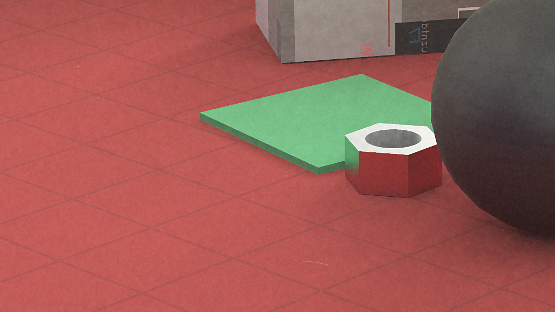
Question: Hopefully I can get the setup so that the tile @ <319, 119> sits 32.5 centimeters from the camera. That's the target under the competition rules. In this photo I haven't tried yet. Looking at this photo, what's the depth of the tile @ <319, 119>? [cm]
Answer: 84.9 centimeters

